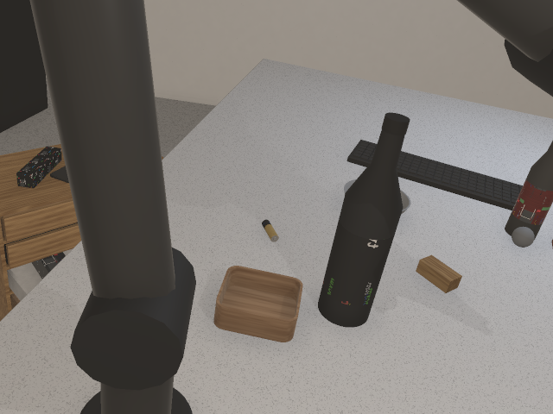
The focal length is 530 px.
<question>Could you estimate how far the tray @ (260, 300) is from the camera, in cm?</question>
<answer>Approximately 75.9 centimeters.</answer>
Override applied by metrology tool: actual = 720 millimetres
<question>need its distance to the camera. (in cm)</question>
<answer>72 centimeters.</answer>
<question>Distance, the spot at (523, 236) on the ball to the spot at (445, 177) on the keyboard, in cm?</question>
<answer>Approximately 24.7 centimeters.</answer>
